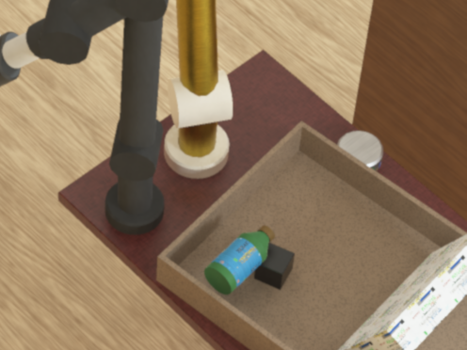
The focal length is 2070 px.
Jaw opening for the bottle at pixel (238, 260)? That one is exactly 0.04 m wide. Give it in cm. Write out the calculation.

True span = 4.0 cm (given)
Answer: 4.0 cm
